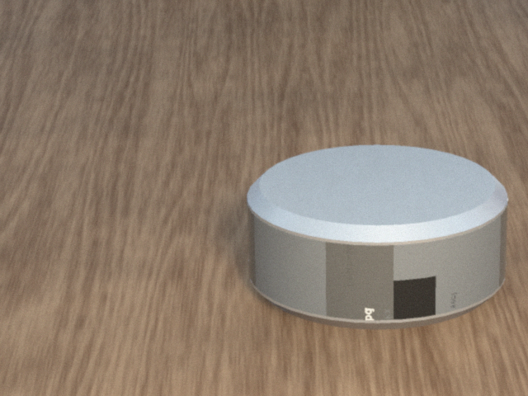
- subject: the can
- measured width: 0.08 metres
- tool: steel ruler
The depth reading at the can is 0.57 metres.
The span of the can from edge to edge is 0.08 metres.
